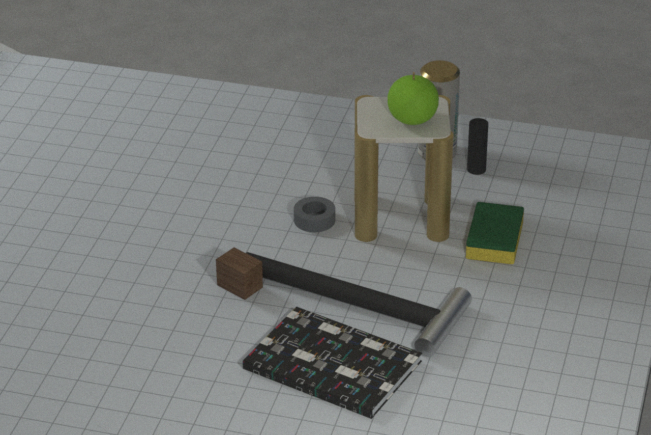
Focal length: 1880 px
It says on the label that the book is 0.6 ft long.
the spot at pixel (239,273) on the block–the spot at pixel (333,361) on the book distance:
0.6 ft.
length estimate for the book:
0.6 ft.
